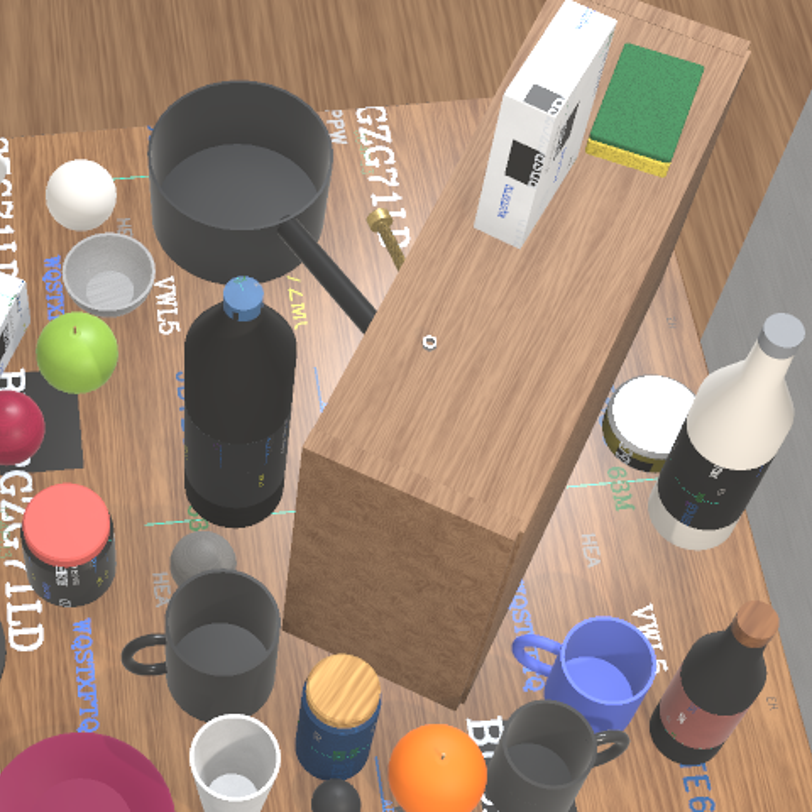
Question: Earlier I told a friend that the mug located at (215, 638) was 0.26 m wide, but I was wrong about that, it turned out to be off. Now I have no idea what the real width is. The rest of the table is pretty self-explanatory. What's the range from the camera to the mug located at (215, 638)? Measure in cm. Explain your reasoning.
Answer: Actual span ≈ 10.5 cm
Endpoints: (168, 607), (273, 683)
Span in the image = √((273 − 168)² + (683 − 607)²) = 130 px
Focal length ≈ 1950 px
Distance = focal length × actual span ÷ span in the image = 1950 × 10.5 ÷ 130 = 157.5 cm
